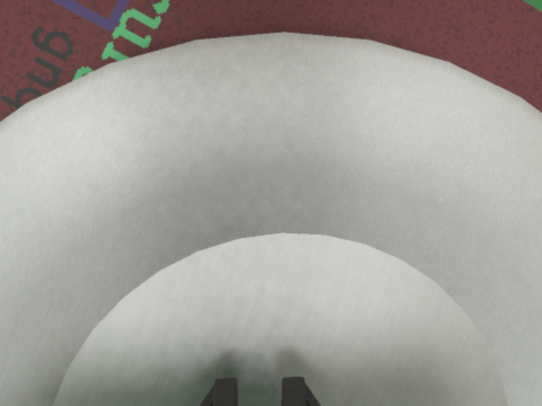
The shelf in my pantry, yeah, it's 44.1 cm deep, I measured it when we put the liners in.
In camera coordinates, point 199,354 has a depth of 14.6 cm.
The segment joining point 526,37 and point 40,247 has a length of 15 cm.
